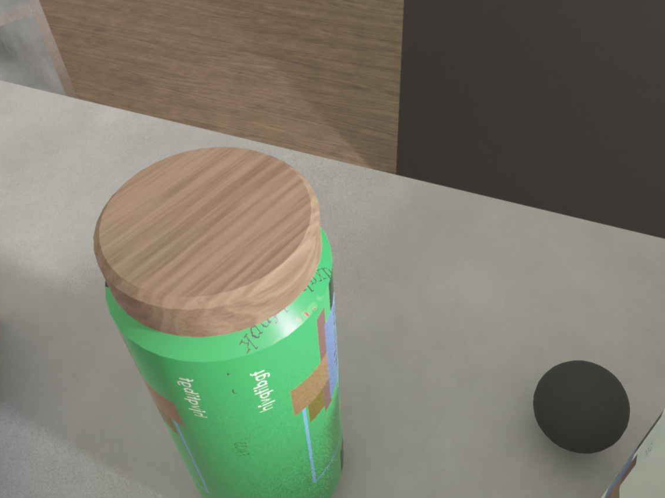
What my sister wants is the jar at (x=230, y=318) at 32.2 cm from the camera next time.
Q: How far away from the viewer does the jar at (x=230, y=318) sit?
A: 15 cm
